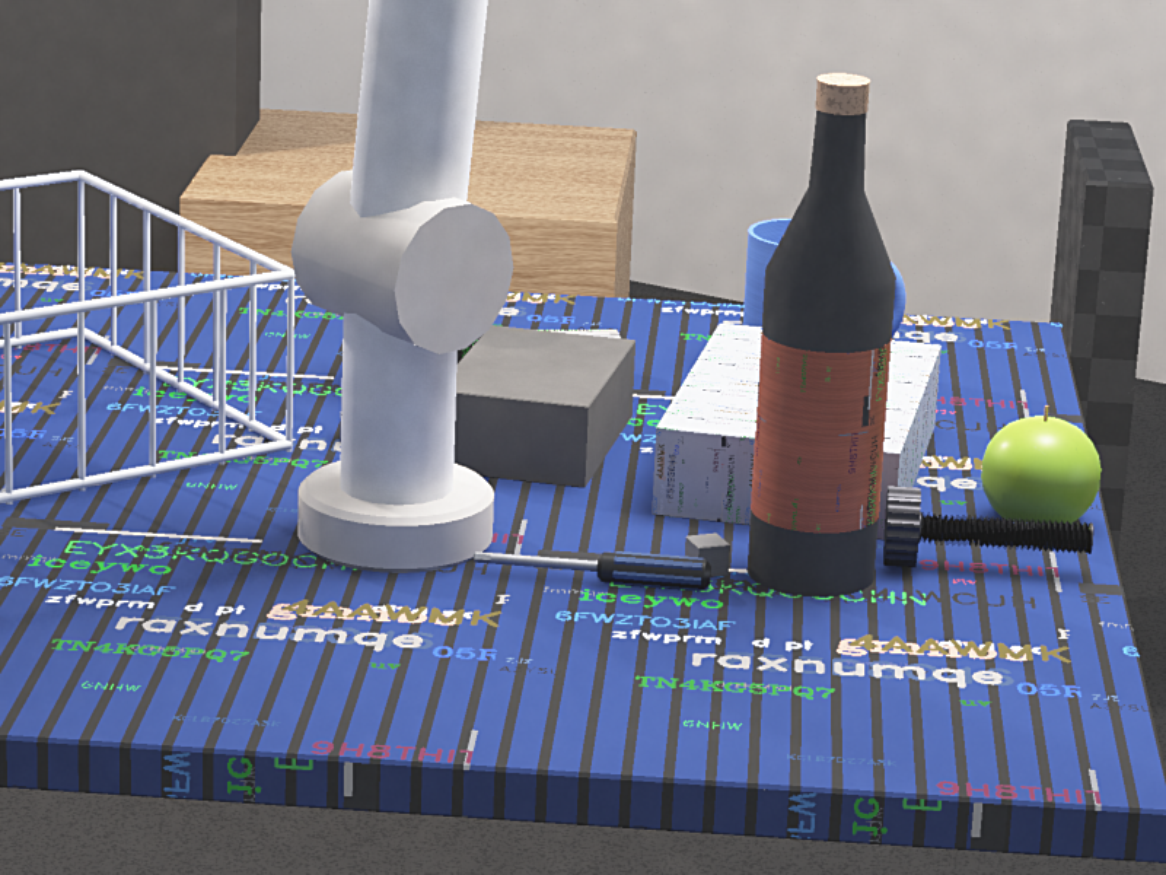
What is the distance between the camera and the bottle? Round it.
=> 6 ft
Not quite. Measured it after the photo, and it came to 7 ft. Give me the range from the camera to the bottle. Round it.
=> 7 ft
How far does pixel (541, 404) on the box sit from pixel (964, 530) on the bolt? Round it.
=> 1 ft
